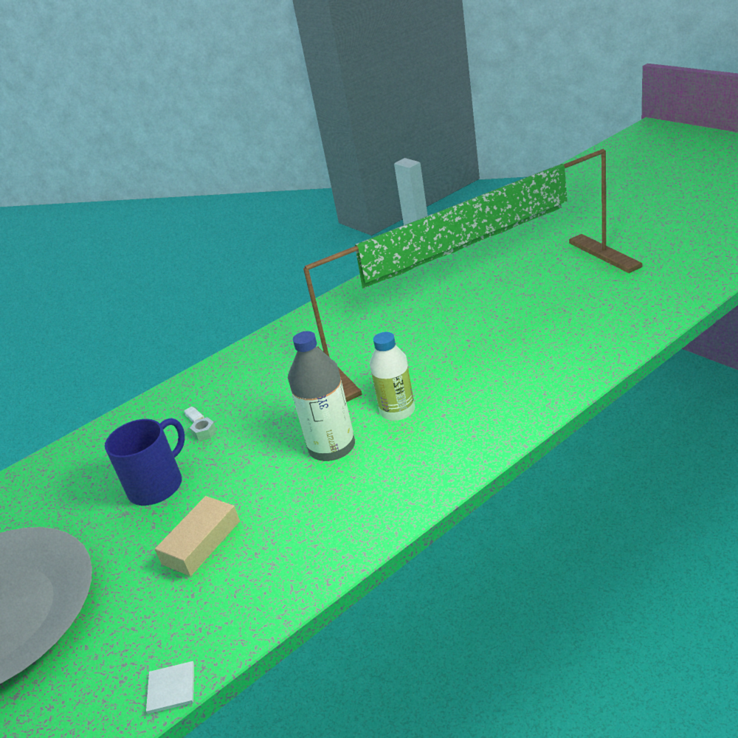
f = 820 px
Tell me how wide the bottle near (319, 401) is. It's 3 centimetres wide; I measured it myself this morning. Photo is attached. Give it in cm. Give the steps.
Physical span = 3.0 cm (your figure)
Answer: 3.0 cm
